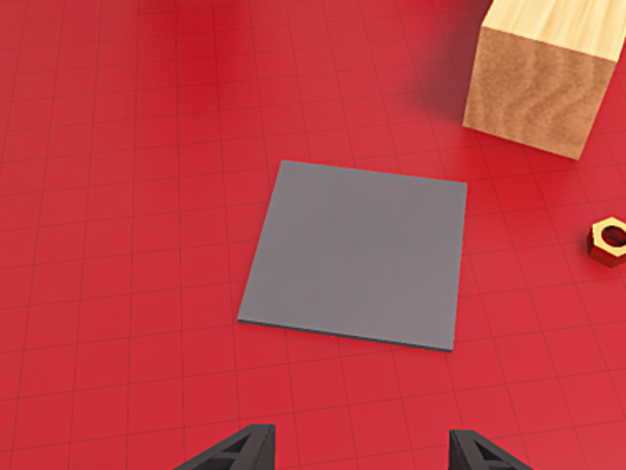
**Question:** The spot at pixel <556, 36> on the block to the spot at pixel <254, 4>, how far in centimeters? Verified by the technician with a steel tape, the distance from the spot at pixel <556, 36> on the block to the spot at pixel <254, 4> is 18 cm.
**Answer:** 18 cm

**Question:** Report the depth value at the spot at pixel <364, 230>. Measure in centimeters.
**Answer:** Approximately 31 cm

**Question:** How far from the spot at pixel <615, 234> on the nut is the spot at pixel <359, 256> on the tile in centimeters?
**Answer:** Approximately 11 cm

